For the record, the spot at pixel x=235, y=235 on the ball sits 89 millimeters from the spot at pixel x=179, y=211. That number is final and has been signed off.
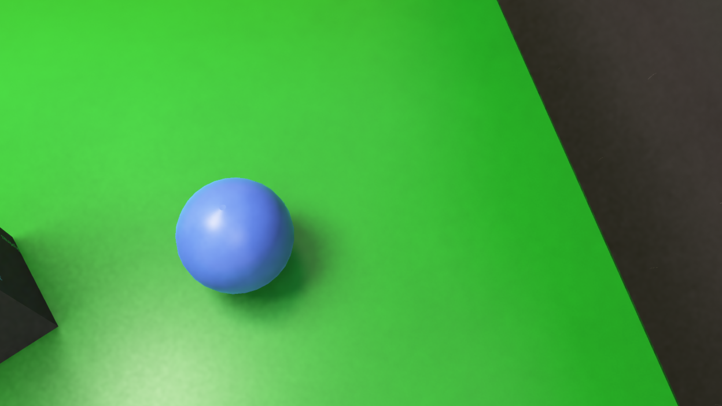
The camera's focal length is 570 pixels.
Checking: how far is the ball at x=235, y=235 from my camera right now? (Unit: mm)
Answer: 270 millimeters
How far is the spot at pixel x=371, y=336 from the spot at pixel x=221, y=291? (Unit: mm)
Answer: 82 millimeters
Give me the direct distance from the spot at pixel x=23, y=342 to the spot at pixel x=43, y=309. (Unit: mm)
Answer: 19 millimeters
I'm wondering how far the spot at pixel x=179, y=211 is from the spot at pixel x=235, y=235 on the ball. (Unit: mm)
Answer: 89 millimeters
